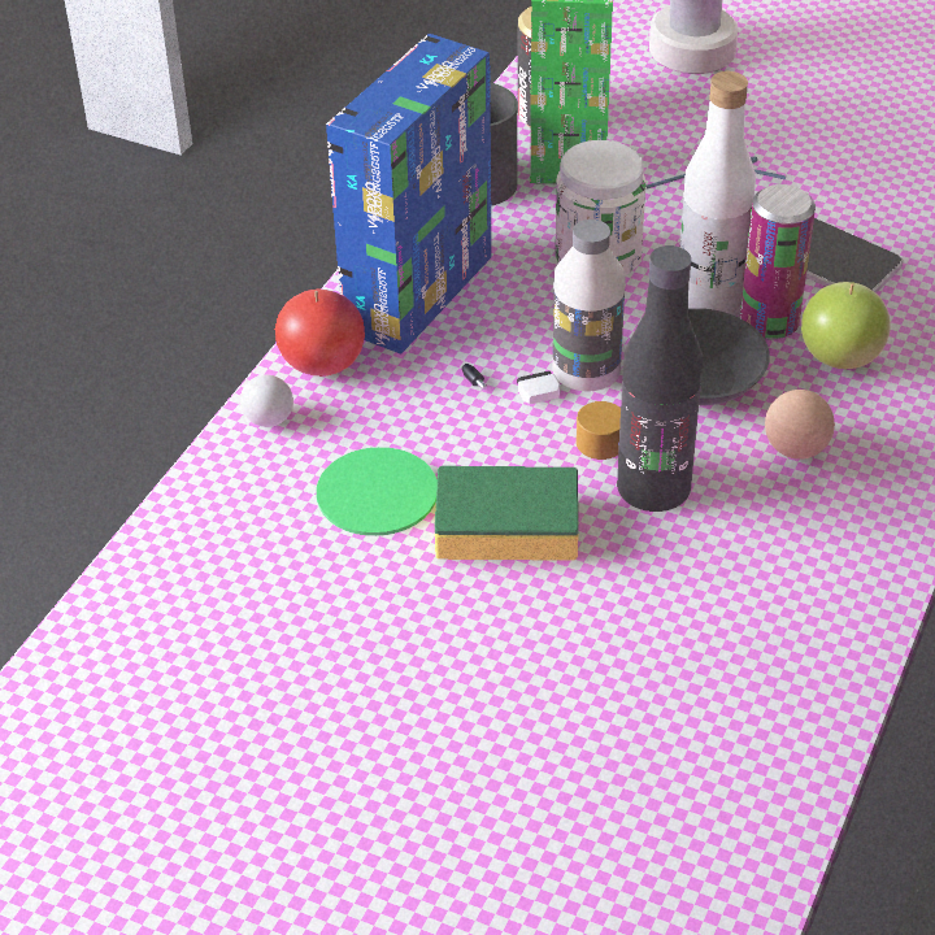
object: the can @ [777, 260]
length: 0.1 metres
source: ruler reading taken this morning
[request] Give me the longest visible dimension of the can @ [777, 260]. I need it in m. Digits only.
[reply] 0.1
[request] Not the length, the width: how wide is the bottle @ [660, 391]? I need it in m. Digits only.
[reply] 0.04
